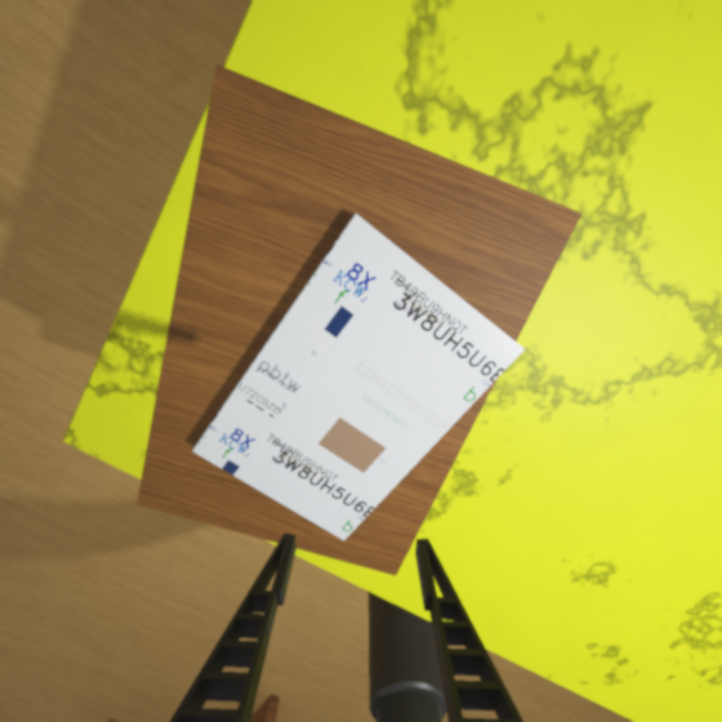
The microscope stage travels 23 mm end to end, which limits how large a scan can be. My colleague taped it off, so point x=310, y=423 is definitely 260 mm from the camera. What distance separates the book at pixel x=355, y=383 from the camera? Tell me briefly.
249 mm from the camera.
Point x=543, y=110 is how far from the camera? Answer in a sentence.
The depth is 208 mm.
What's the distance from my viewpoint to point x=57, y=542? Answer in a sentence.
The depth is 1081 mm.
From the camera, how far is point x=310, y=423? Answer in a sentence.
I'll go with the given 260 mm.
